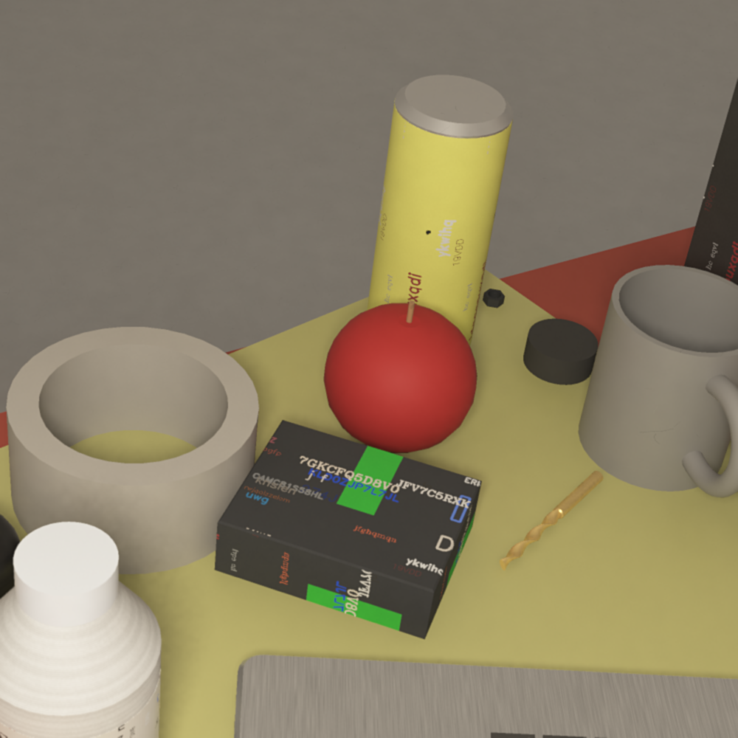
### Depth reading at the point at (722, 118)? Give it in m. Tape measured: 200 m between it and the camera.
It looks closer to 2.898 m, so I'd double-check that 200 m.

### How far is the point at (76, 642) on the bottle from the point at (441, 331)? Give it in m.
0.258 m or so.

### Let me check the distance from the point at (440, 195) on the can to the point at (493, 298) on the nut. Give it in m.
Looks like 0.12 m.

